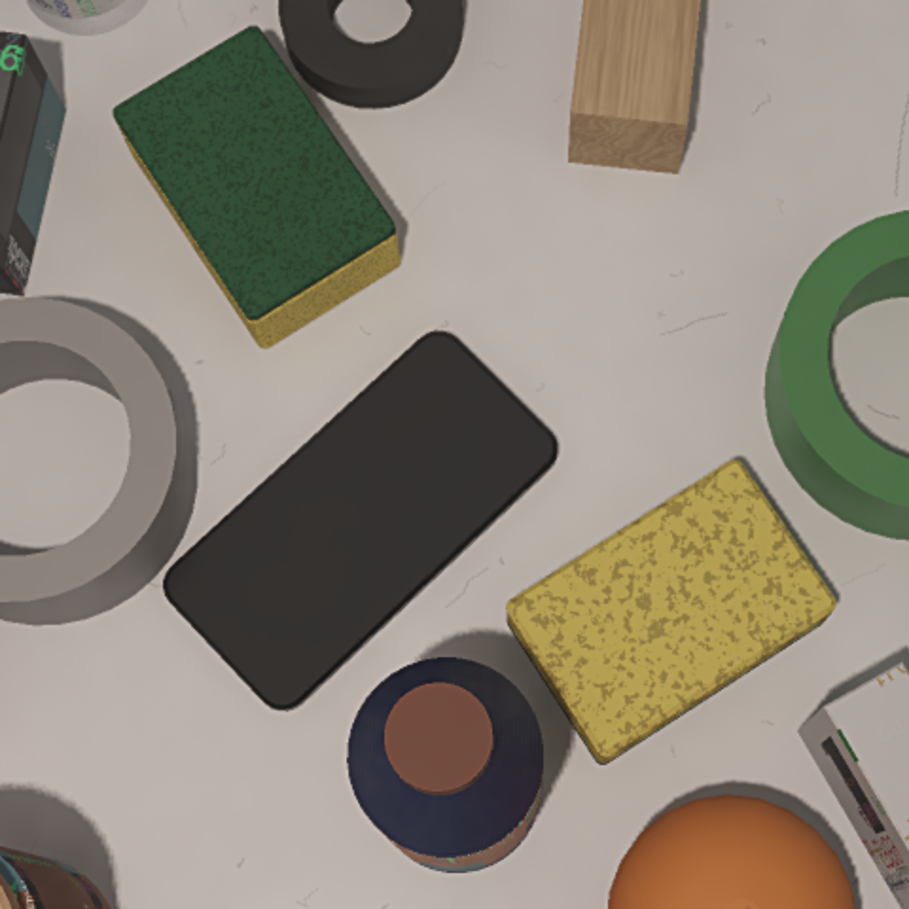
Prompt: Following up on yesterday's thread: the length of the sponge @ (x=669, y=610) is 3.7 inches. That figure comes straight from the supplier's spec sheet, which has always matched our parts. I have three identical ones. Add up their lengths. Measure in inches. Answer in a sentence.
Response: Going by the figure you gave, it's 11.1 inches.

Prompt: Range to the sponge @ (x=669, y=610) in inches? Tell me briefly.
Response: 26.8 inches.

